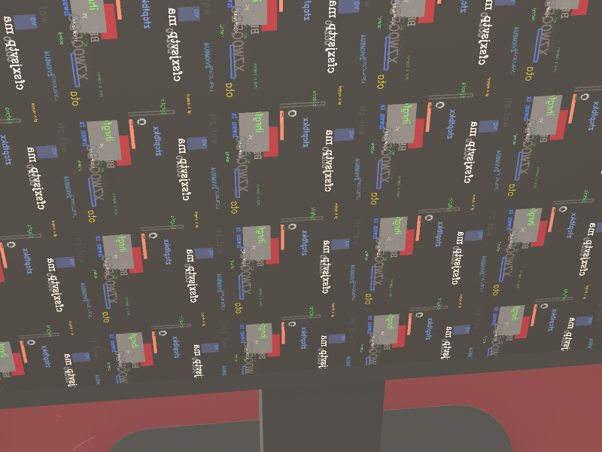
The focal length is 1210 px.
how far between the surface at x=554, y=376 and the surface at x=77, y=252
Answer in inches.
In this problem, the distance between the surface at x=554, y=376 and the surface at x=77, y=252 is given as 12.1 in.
12.1 in.
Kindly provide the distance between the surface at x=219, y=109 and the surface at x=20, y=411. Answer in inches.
11.3 in.
